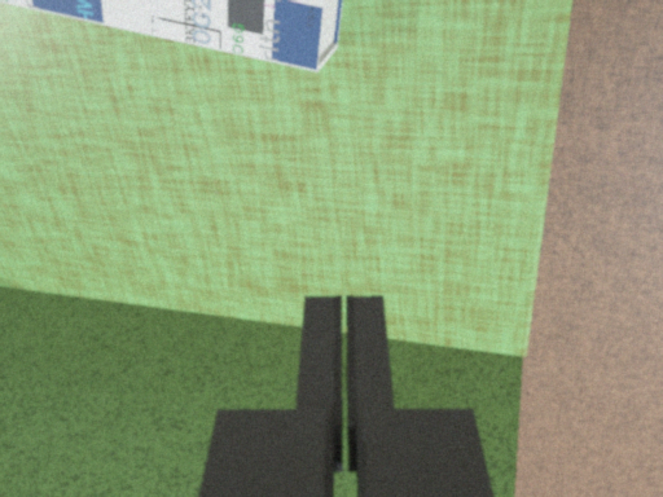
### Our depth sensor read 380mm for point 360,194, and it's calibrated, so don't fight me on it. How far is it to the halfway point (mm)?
That would be 190mm.

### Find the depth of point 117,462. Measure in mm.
It's 738mm away.

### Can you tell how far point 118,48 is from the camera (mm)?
Depth: 368mm.

